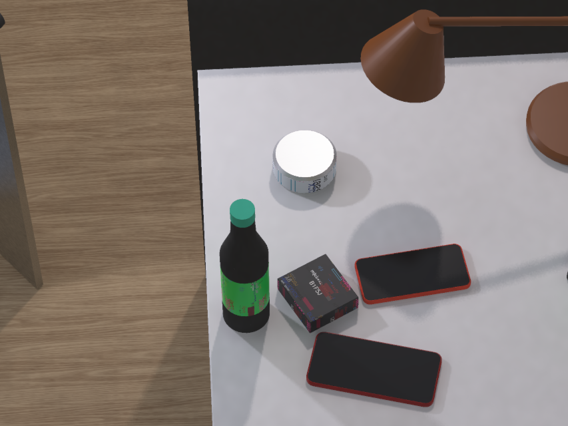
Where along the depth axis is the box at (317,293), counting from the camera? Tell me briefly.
It's about 2.6 m away.
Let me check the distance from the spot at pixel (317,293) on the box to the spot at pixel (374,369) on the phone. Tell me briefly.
Somewhere around 0.12 m.
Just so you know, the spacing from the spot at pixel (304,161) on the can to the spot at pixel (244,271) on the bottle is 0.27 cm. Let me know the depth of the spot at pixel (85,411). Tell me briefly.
The spot at pixel (85,411) sits about 3.35 m away.
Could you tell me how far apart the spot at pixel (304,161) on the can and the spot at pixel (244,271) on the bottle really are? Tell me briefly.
Roughly 0.27 m. The 0.27 cm figure must have the wrong number or unit.
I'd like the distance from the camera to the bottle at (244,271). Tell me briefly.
The camera is 2.48 m from the bottle at (244,271).
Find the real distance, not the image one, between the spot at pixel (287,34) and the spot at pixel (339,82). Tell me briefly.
~0.17 m
